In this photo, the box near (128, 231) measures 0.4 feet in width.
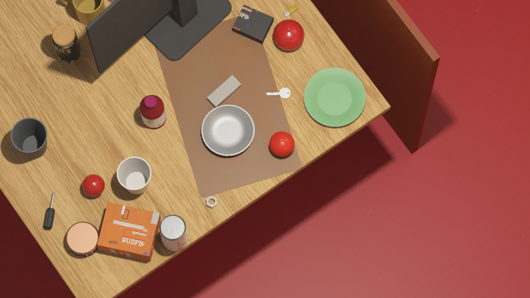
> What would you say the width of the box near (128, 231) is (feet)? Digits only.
0.4
